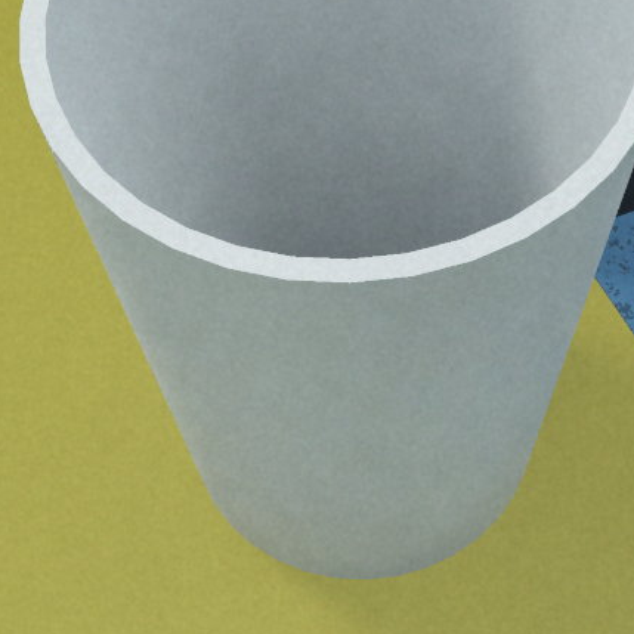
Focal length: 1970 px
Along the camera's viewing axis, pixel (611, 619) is 29.5 centimeters out.
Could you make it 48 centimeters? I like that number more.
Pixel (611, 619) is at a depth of 29.5 centimeters.
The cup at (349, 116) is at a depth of 29.4 centimeters.
